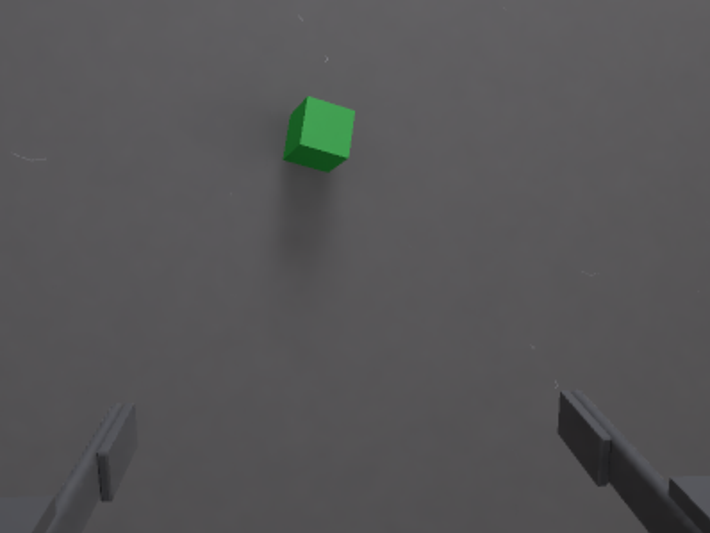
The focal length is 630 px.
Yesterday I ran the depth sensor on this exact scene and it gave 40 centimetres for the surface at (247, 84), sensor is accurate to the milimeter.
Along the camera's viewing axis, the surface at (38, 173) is 34 centimetres out.
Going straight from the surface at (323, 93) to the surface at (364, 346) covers 17 centimetres.
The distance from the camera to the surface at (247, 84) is 40 centimetres.
